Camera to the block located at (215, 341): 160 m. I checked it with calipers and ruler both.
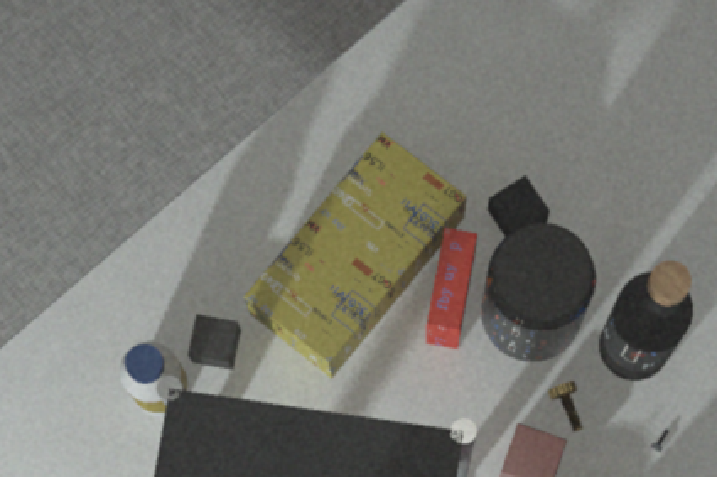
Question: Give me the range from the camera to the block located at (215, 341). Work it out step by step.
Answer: 160 m can't be right, so I'll go by the picture.
Physical size ~ 3.9 cm
Opposite edges: (191, 337), (237, 346)
Size in the image = sqrt((237 - 191)**2 + (346 - 337)**2) = 47 px
Focal length ~ 1910 px
Distance = focal length * physical size / size in the image = 1910 * 3.9 / 47 = 158.5 cm
